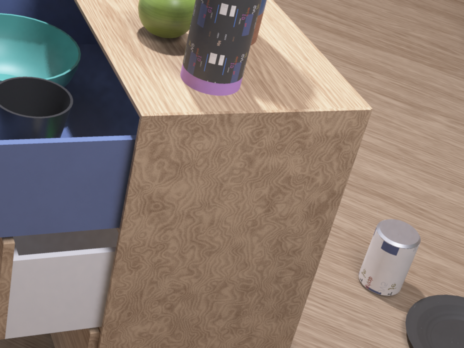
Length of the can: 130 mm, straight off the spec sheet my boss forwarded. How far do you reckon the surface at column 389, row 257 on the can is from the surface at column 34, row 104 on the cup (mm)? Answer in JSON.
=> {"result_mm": 667}
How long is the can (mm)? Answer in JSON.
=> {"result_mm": 130}
